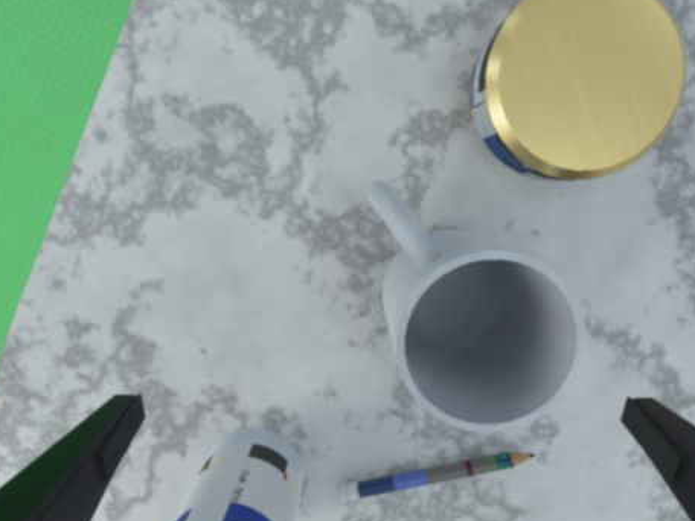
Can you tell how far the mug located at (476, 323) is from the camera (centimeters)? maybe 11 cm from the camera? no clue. About 25cm.
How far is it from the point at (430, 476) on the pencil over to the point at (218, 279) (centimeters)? About 15.6cm.
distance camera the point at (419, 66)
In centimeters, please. About 23.4cm.
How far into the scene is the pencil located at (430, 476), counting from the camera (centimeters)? About 25.9cm.
